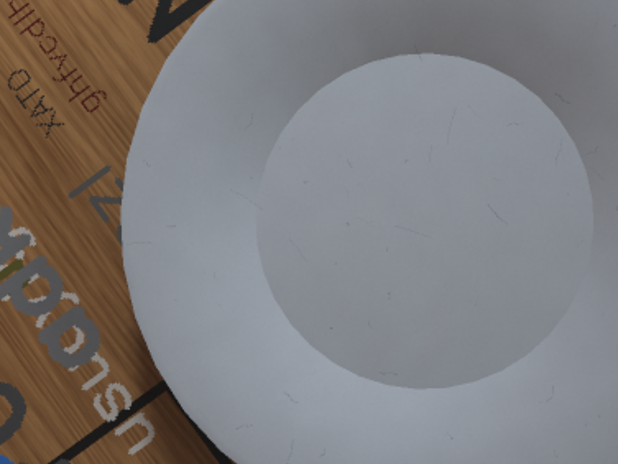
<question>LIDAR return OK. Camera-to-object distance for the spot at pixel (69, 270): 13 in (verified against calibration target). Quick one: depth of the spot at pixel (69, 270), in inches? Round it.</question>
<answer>The stated value is 13 in.</answer>
